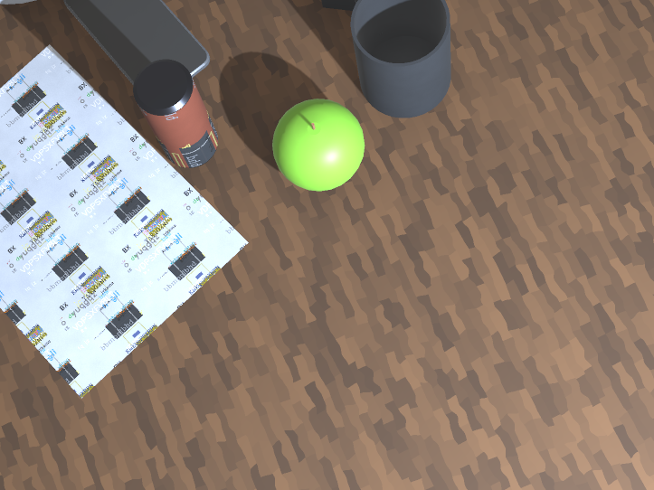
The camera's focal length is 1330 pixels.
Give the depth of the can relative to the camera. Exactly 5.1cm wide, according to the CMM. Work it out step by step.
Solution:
Real size = 5.1 cm, as given
Opposite edges: (150, 126), (202, 100)
Apparent size = √((202 − 150)² + (126 − 100)²) = 58 px
Depth = focal length × real size / apparent size = 1330 × 5.1 / 58 = 116.9 cm
